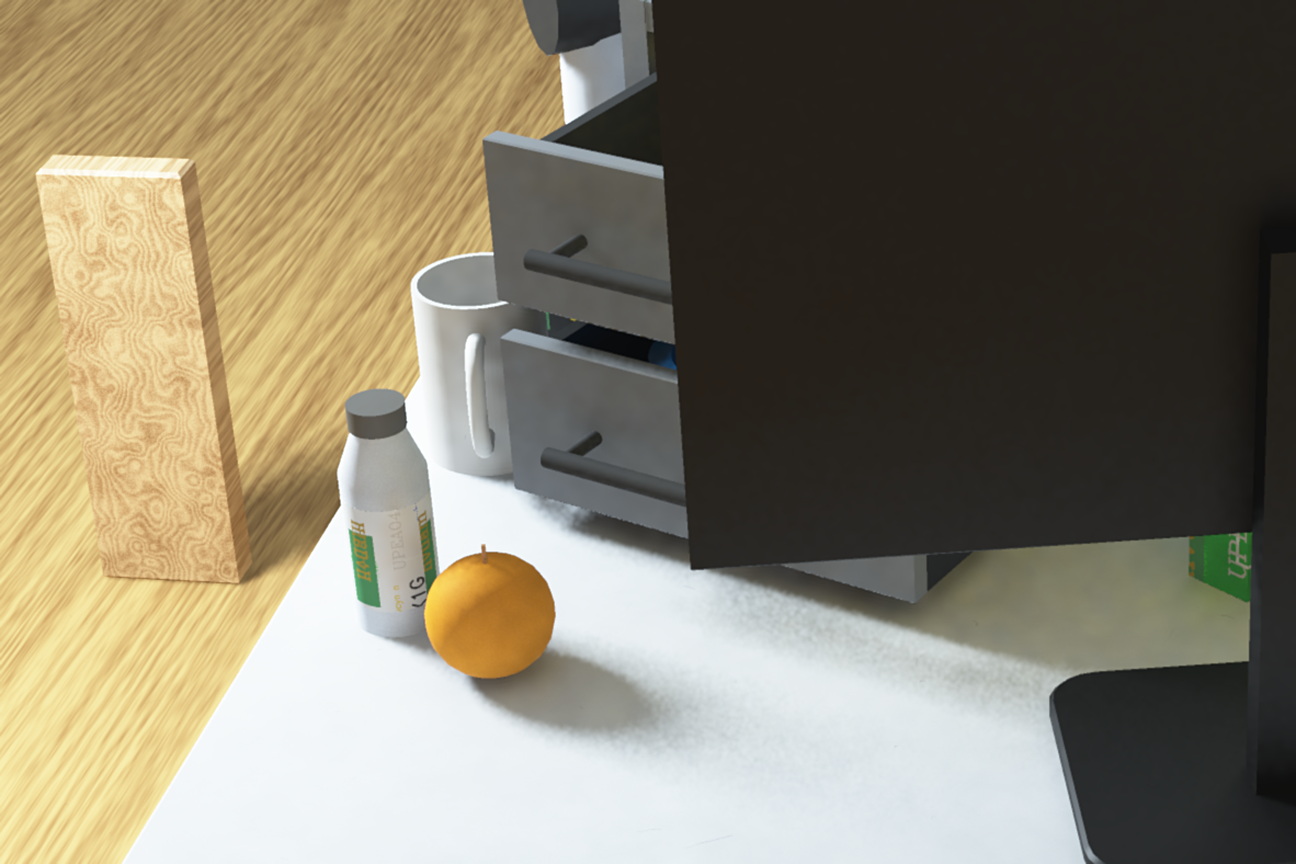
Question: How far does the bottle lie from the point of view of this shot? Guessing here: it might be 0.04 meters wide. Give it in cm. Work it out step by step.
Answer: Actual size ≈ 4.4 cm
Endpoints: (343, 517), (432, 507)
Size in the image = √((432 - 343)² + (517 - 507)²) = 90 px
Focal length ≈ 3190 px
Distance from the camera = focal length · actual size / size in the image = 3190 · 4.4 / 90 = 156.0 cm
